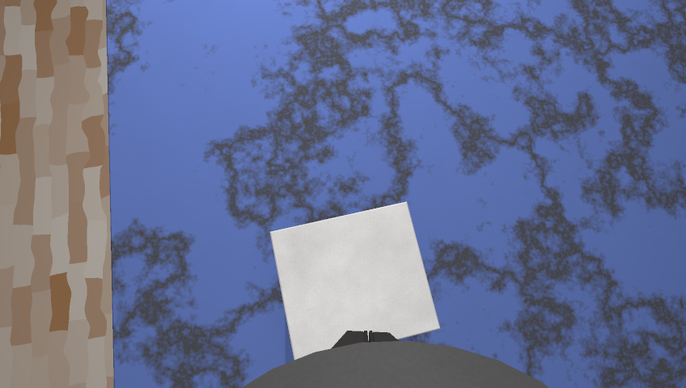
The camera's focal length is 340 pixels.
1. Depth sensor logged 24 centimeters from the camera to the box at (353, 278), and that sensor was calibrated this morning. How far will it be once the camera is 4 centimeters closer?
20 centimeters
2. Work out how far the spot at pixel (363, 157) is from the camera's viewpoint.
roughly 34.7 centimeters
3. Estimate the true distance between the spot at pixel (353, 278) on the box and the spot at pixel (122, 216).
roughly 23.5 centimeters
